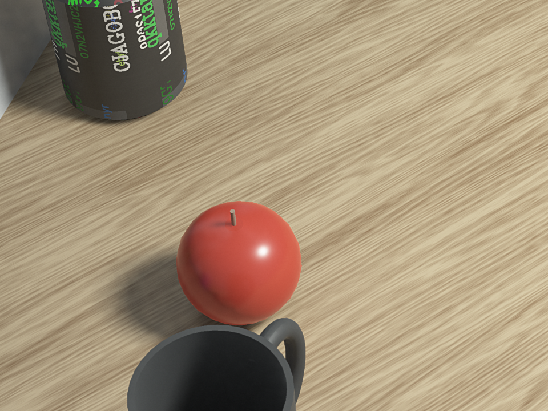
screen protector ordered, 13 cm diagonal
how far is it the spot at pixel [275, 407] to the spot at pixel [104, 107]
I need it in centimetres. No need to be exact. 29
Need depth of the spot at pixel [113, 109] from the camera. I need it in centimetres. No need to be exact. 81
